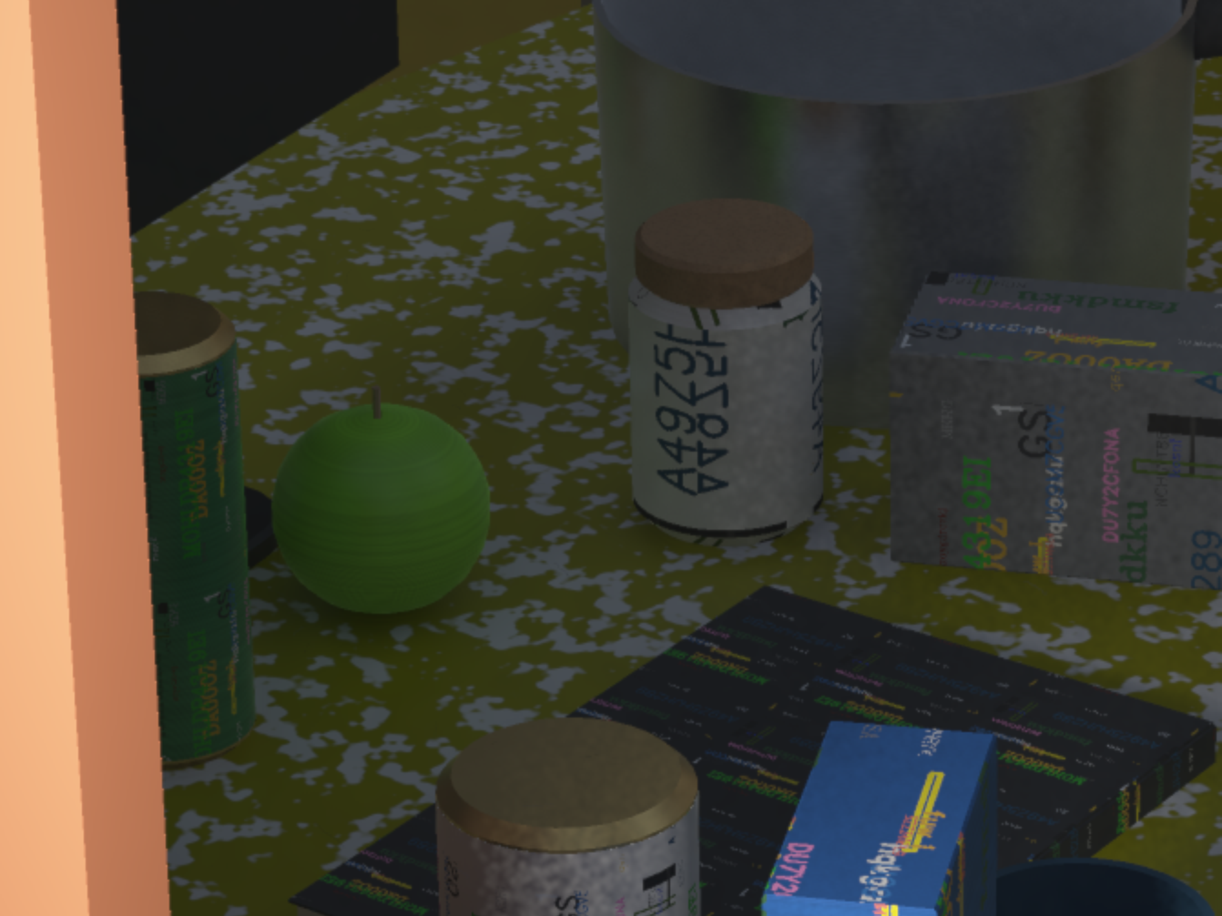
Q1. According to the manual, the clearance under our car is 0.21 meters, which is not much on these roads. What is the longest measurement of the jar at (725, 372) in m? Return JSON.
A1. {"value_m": 0.11}

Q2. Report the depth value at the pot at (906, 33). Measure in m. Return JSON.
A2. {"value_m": 2.17}

